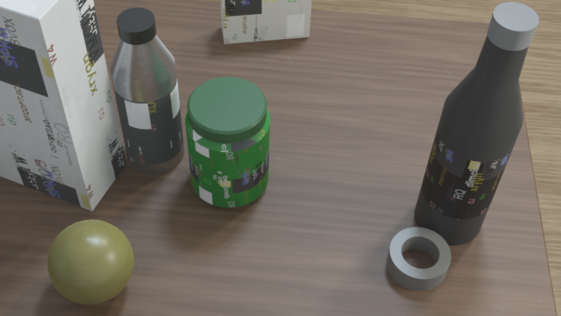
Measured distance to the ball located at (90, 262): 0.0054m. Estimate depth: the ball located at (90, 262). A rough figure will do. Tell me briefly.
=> Roughly 0.57m. The 0.0054m figure must have the wrong number or unit.
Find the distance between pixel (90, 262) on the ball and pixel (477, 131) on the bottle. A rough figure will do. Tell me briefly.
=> 0.3m or so.
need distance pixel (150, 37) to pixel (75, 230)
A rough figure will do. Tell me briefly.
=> 0.16m or so.
